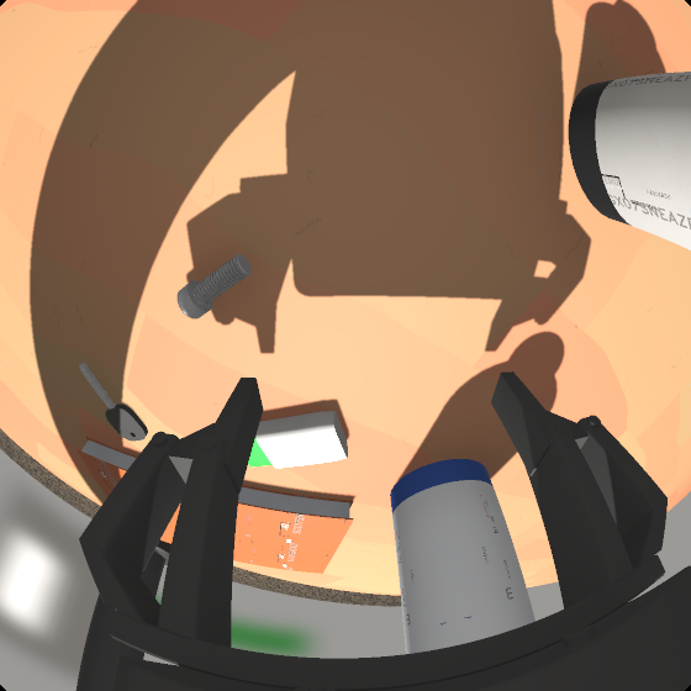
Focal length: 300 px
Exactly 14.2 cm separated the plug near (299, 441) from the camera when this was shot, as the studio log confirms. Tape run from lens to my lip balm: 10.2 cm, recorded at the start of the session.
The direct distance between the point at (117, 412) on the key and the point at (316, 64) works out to 20.9 cm.
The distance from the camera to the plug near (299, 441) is 14.2 cm.
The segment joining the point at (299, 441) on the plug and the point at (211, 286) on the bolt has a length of 8.3 cm.
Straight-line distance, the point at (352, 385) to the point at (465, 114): 12.6 cm.
